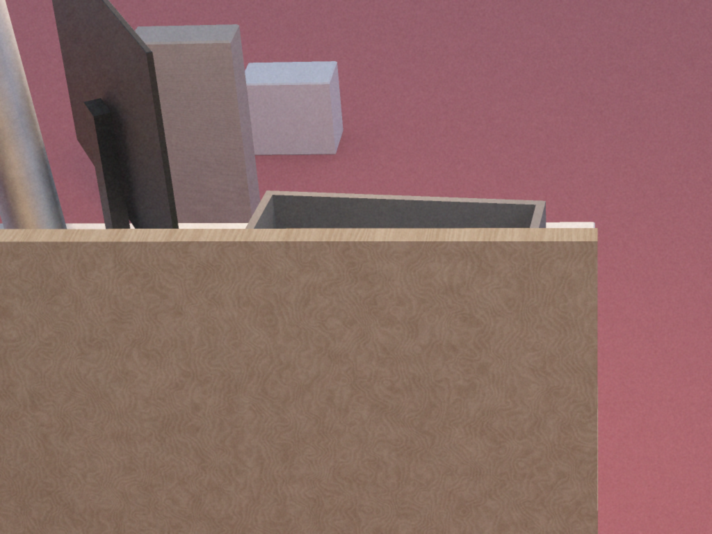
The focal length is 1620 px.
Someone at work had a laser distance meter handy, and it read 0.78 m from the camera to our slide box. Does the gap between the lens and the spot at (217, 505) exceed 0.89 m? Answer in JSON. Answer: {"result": true}
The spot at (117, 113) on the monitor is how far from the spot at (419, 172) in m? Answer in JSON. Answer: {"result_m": 1.94}
